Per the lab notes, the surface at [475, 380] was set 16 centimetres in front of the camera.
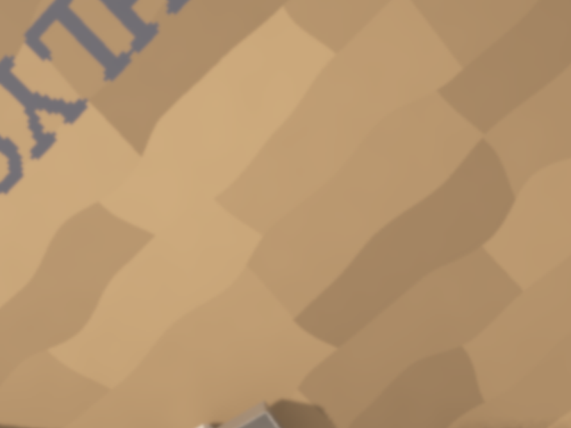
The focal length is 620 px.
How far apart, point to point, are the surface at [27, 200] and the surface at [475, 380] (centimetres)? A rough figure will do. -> 12
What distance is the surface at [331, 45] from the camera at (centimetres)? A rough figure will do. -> 14
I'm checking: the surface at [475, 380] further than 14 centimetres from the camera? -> Yep
